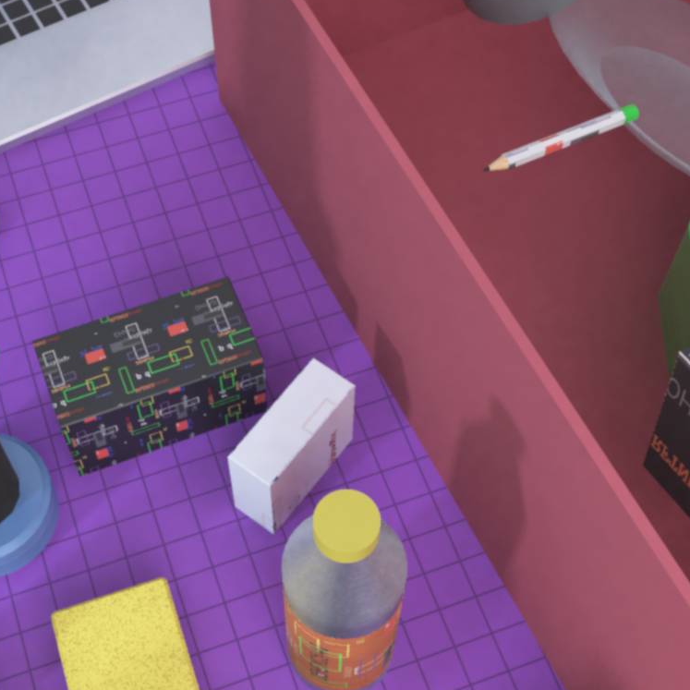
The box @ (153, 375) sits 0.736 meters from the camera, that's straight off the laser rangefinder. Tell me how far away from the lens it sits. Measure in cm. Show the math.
Depth = 73.6 cm (your figure)
Answer: 73.6 cm
